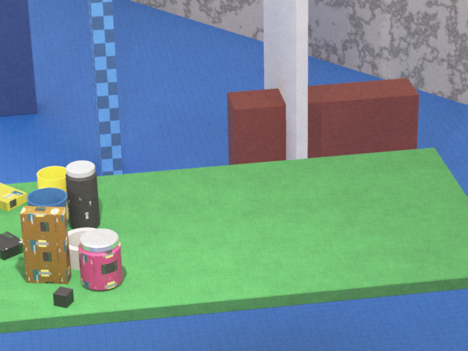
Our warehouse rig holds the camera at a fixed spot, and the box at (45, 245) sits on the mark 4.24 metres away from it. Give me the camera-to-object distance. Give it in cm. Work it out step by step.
Depth = 424.0 cm (as stated)
Answer: 424.0 cm
